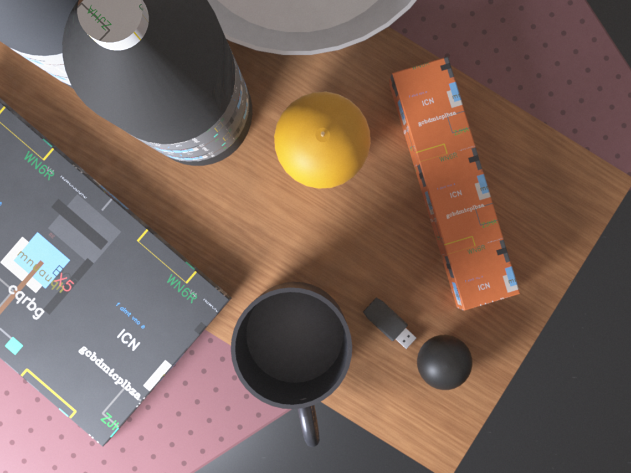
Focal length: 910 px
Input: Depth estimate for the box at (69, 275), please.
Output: roughly 70 cm
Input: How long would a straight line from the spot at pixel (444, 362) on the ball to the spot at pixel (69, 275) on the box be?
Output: roughly 30 cm
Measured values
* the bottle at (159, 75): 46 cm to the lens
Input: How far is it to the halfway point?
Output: 23 cm
